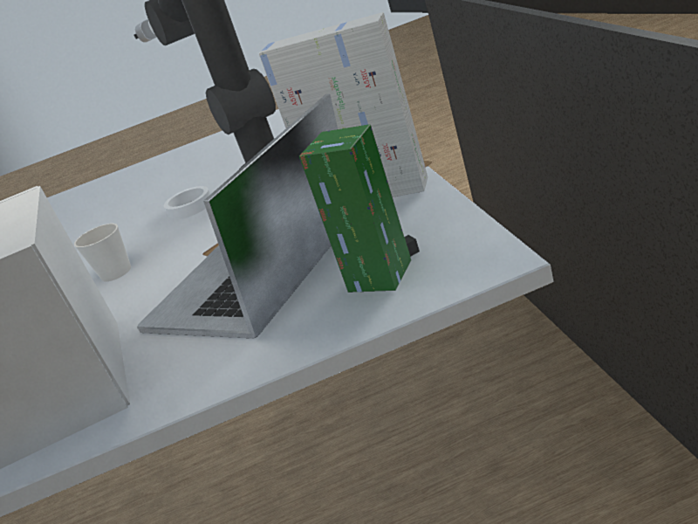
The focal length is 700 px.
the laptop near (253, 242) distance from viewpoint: 90.4 centimetres
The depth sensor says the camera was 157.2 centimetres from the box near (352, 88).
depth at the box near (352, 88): 157.2 centimetres
